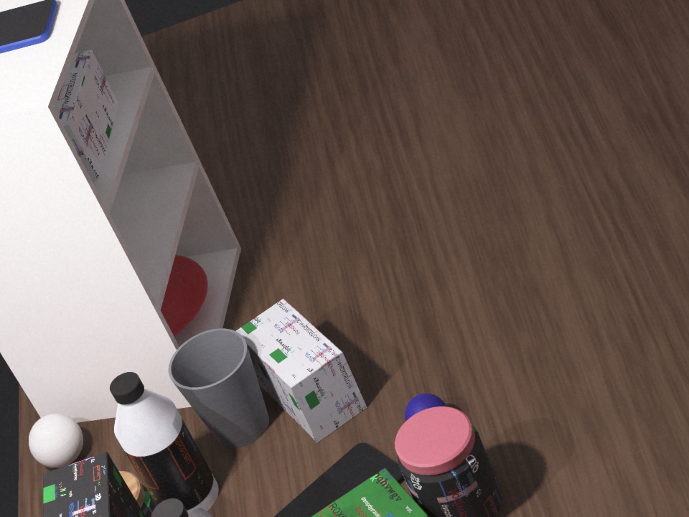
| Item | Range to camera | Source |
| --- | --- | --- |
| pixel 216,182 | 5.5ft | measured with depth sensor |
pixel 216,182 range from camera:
5.5ft.
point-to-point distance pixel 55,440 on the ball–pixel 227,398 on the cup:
0.5ft.
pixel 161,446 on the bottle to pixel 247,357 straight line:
0.3ft.
